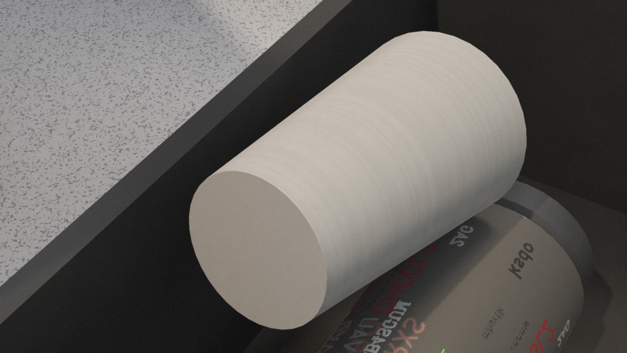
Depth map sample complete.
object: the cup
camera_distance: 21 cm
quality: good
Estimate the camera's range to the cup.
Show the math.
Depth = 21.0 cm (given)
Answer: 21.0 cm
